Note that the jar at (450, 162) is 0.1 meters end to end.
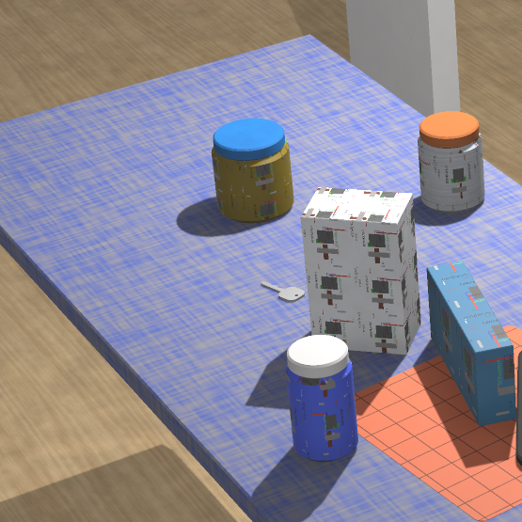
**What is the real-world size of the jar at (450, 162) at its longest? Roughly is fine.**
0.1 meters.

